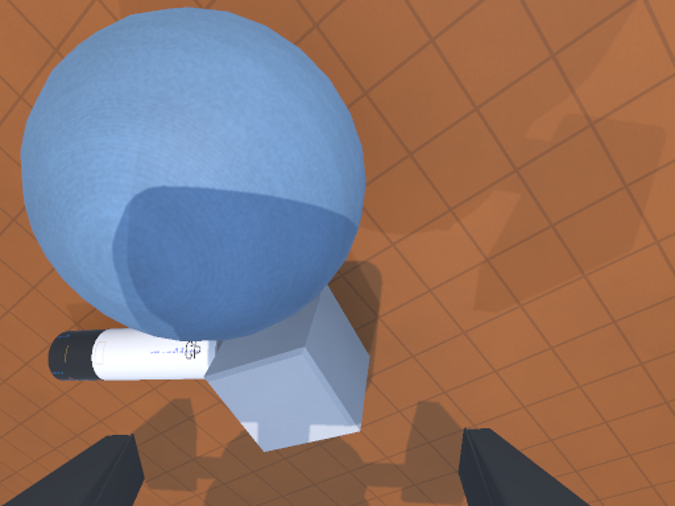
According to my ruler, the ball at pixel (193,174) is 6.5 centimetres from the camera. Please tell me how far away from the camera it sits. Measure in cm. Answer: 6.5
